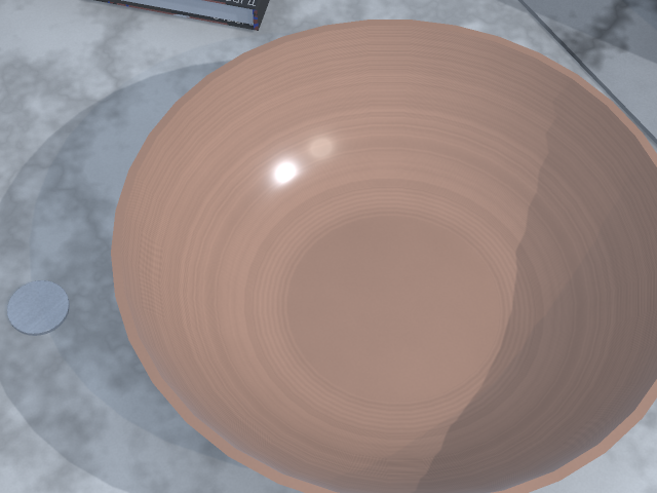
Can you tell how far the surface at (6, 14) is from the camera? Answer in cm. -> About 45.3 cm.
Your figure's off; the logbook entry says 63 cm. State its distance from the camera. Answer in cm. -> That's 63 cm.
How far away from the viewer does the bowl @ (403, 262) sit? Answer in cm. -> That's 53.4 cm.
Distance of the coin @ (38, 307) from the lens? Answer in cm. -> Depth: 52 cm.
